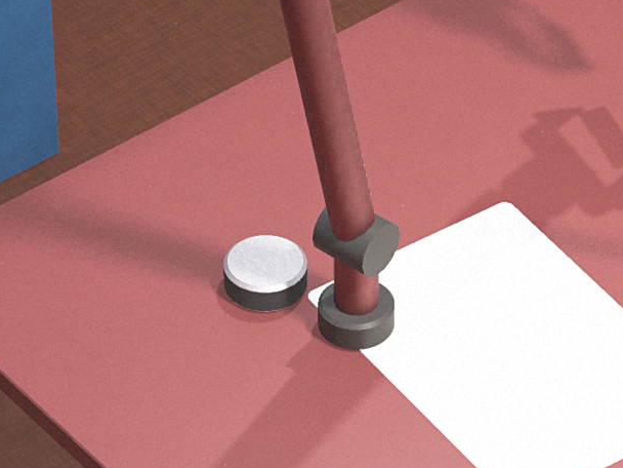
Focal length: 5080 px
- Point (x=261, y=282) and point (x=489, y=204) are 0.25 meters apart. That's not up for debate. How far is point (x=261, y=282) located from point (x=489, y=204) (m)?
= 0.25
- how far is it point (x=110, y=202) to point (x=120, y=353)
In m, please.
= 0.2
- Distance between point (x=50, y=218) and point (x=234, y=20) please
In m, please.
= 1.36
